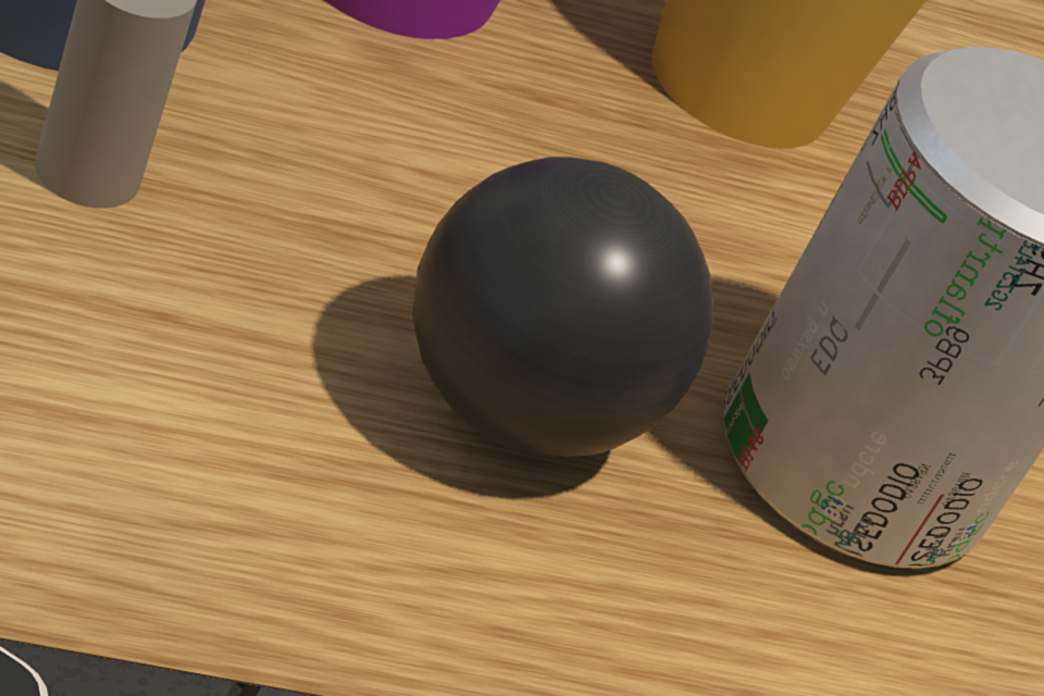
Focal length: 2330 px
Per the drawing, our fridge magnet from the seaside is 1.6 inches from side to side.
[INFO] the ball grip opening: 2.7 inches
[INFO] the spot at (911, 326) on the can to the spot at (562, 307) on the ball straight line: 3.1 inches
